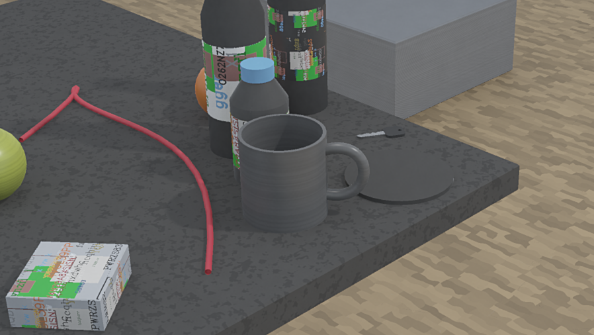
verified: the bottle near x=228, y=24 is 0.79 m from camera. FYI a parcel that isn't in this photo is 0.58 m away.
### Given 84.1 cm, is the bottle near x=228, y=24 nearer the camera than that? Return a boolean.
true

